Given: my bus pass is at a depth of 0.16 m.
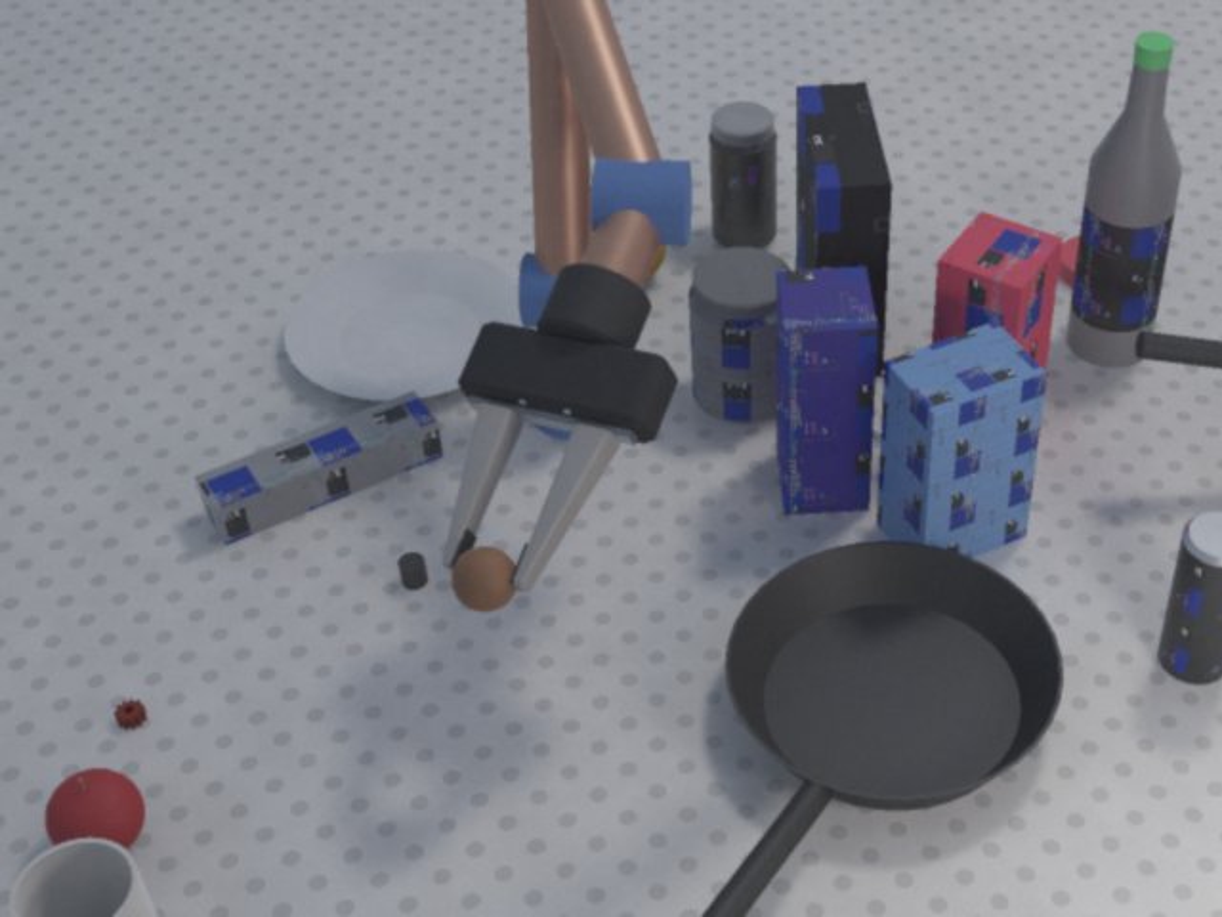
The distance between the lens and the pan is 1.33 m.
